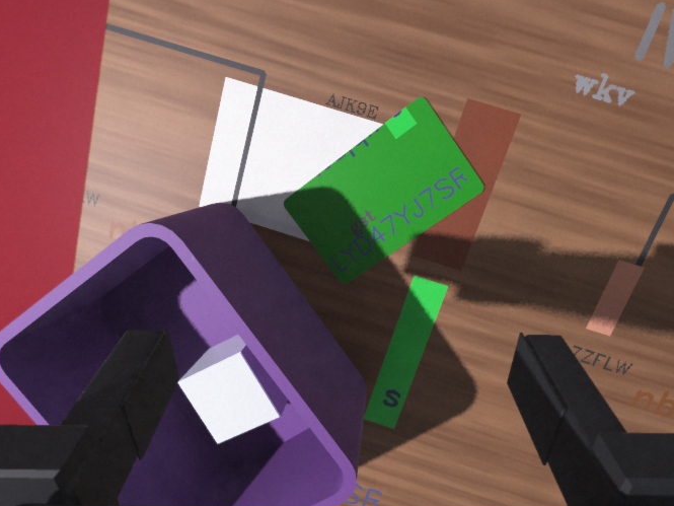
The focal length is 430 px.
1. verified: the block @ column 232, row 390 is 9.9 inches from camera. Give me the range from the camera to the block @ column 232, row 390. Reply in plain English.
Depth: 9.9 inches.
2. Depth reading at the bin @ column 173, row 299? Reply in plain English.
The depth is 11.6 inches.
